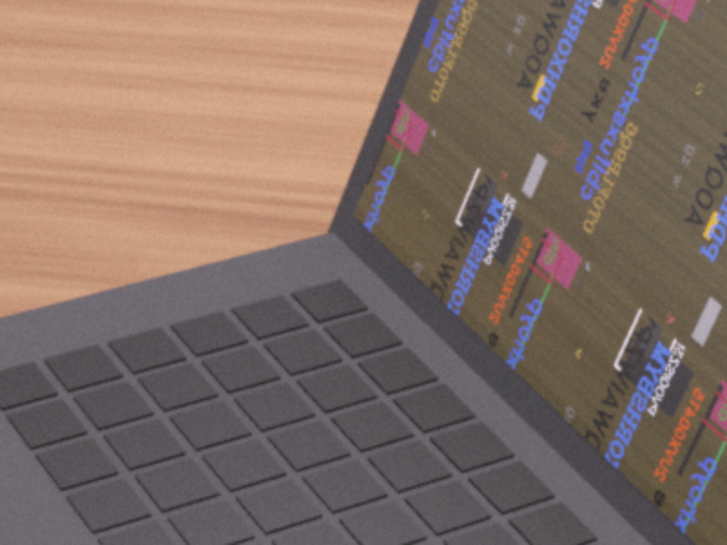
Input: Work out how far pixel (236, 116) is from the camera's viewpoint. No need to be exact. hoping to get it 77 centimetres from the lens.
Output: 80 centimetres
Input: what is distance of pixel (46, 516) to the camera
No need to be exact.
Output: 60 centimetres
